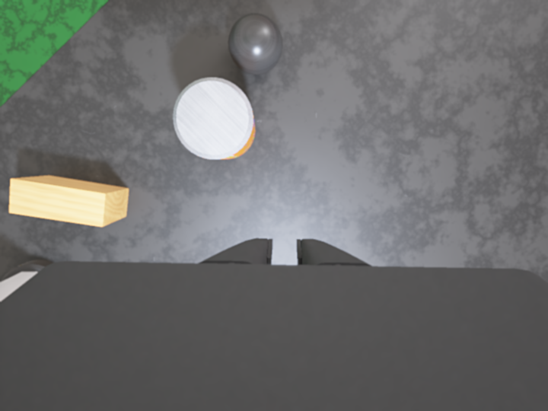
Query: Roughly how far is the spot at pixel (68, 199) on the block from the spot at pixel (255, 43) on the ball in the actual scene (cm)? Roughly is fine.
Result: 26
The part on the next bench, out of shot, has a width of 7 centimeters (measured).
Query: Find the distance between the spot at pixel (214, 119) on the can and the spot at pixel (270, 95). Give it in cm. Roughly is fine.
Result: 13
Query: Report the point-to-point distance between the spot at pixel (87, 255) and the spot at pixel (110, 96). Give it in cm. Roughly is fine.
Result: 21
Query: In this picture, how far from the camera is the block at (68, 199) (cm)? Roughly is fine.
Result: 33
